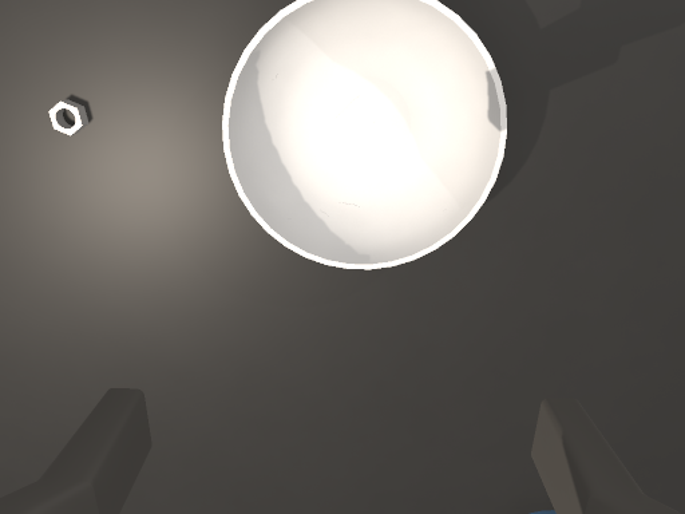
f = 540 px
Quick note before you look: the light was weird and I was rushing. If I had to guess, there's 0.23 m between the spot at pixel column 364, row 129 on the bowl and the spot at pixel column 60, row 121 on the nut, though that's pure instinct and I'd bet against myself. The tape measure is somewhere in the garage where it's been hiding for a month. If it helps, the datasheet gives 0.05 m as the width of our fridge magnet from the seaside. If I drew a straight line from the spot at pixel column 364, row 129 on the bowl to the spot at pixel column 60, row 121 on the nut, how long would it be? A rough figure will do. Approx. 0.17 m.
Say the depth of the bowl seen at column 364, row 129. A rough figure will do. Approx. 0.3 m.
